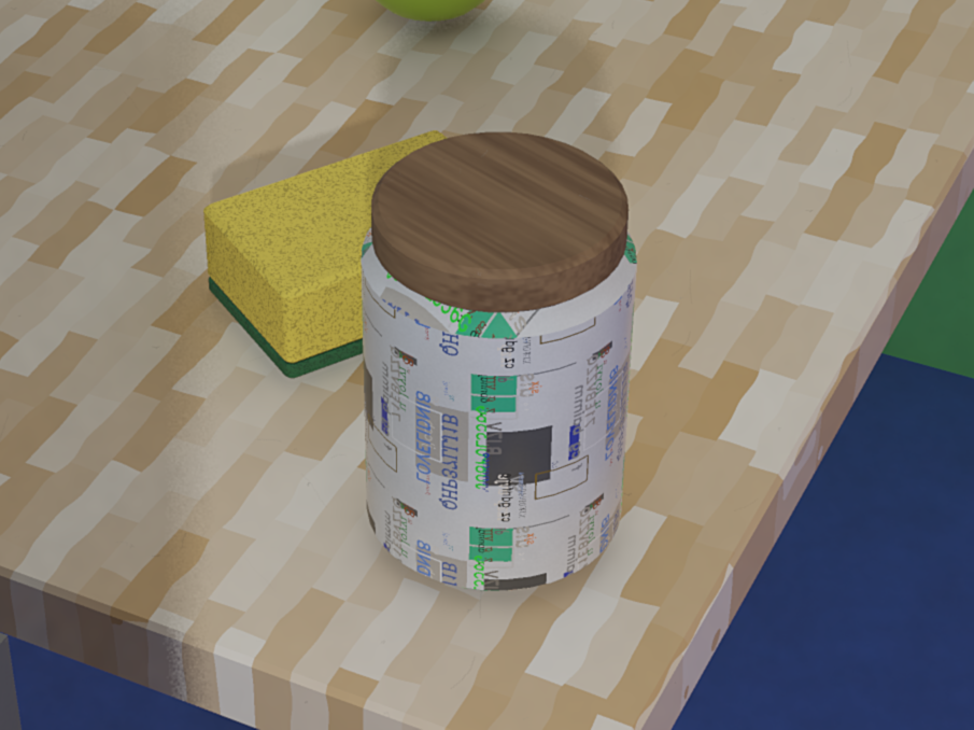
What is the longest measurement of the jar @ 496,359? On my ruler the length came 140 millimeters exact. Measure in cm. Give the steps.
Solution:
Physical size ≈ 14.0 cm (as stated)
There's nothing to calculate: the length is 14.0 cm.
